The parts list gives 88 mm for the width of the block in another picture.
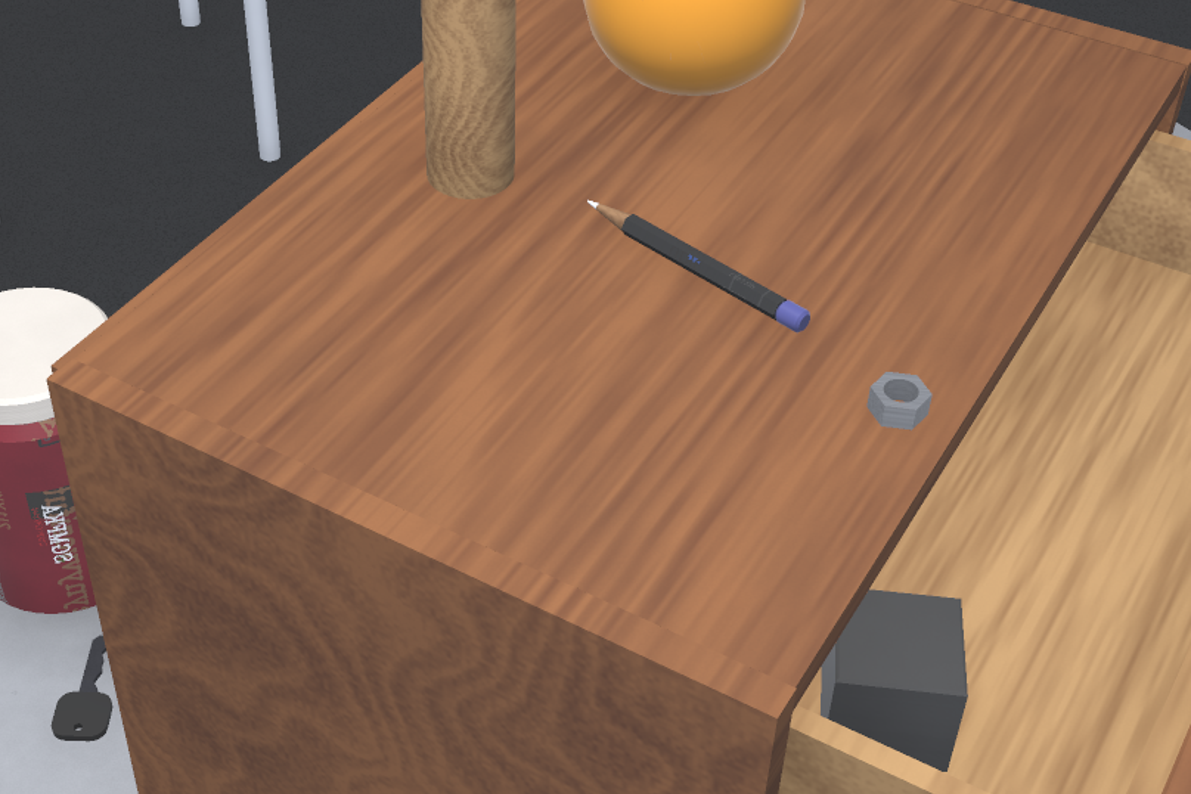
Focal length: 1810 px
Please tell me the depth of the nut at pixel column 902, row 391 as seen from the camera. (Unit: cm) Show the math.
Real size ≈ 1.8 cm
Endpoints: (869, 396), (929, 405)
Size in pixels = √((929 − 869)² + (405 − 396)²) = 61 px
Depth = focal length × real size / size in pixels = 1810 × 1.8 / 61 = 53.4 cm
